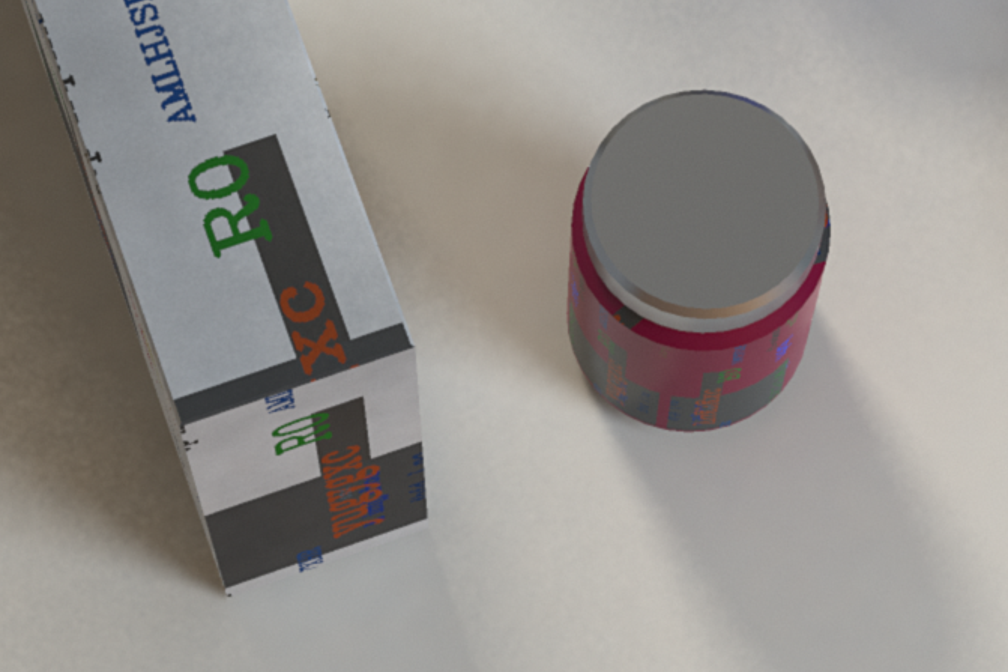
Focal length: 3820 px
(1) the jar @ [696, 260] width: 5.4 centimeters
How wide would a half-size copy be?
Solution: 2.7 centimeters
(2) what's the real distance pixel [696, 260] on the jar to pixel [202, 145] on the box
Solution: Roughly 11.2 centimeters
